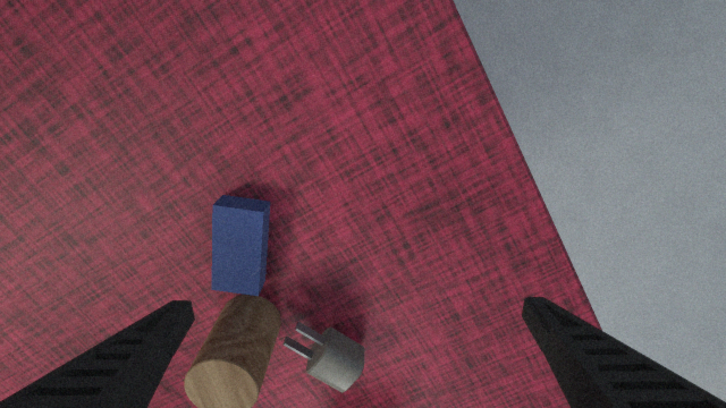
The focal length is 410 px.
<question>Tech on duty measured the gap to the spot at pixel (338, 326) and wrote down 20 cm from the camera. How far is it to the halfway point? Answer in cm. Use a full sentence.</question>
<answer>It works out to 10 cm.</answer>
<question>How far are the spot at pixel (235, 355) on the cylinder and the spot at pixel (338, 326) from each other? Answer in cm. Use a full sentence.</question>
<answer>The straight-line distance between the spot at pixel (235, 355) on the cylinder and the spot at pixel (338, 326) is 5.7 cm.</answer>
